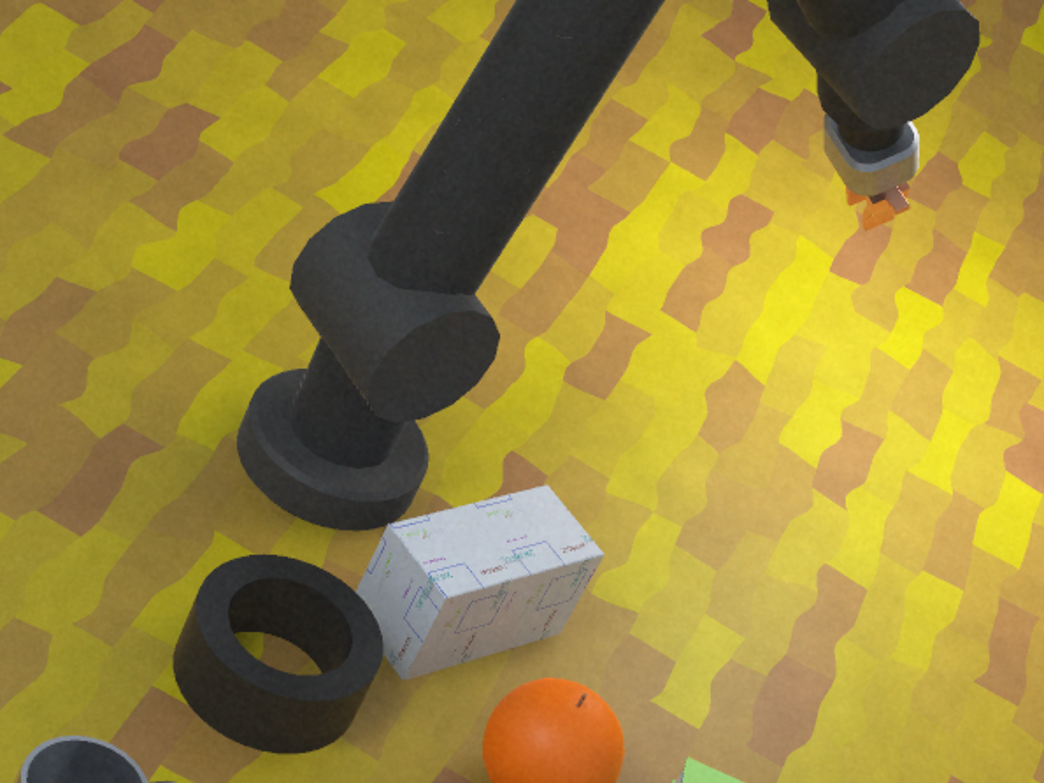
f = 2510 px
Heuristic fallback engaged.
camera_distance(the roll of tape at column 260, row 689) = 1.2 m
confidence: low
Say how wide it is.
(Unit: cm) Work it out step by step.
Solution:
Distance from the camera ~ 144.4 cm
Edges: (190, 611), (363, 697)
Apparent span = sqrt((363 - 190)**2 + (697 - 611)**2) = 193 px
Physical span = distance from the camera * apparent span / focal length = 144.4 * 193 / 2510 = 11.1 cm
